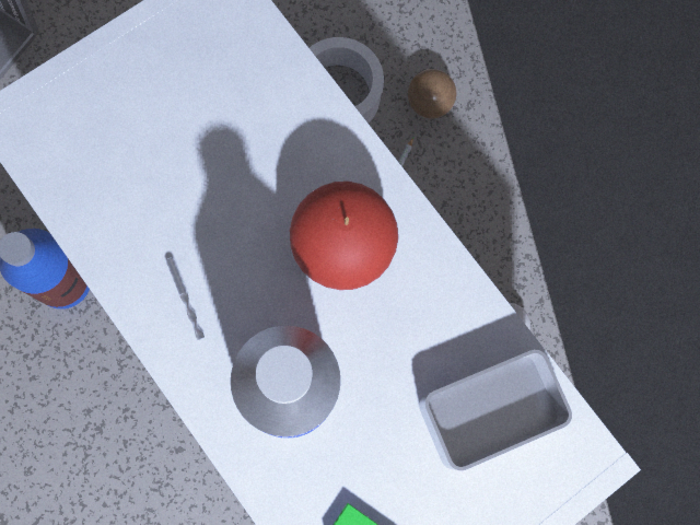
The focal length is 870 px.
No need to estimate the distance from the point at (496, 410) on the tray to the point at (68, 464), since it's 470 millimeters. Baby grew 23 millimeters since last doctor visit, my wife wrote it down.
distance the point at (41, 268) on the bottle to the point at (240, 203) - 267 millimeters
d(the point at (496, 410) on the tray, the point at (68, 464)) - 470 millimeters
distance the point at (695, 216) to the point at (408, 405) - 1358 millimeters
